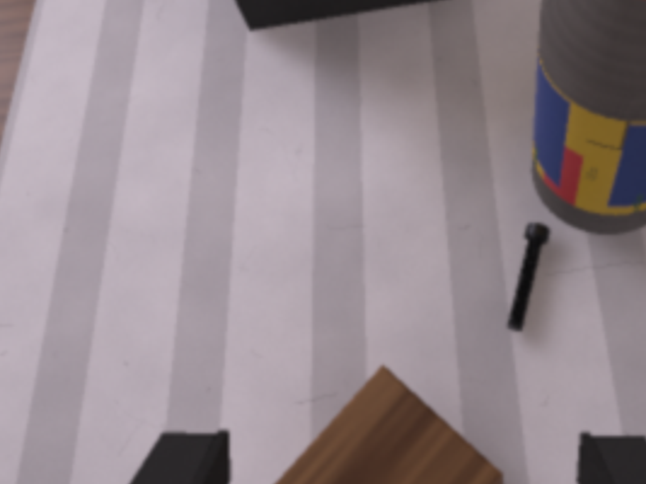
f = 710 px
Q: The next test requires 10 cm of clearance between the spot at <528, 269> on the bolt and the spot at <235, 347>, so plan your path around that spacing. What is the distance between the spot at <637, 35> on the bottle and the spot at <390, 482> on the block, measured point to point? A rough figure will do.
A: Approximately 11 cm
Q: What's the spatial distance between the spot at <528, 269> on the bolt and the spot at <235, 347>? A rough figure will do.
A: Approximately 9 cm
